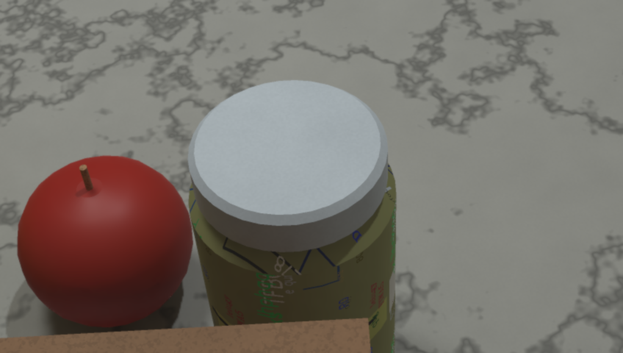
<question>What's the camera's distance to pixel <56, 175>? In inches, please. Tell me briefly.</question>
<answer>Approximately 14.3in.</answer>
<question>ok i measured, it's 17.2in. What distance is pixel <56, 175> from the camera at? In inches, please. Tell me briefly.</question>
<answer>According to the information above, 17.2in.</answer>
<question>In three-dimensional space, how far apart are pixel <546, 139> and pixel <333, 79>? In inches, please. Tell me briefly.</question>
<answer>Straight line: 4.7in.</answer>
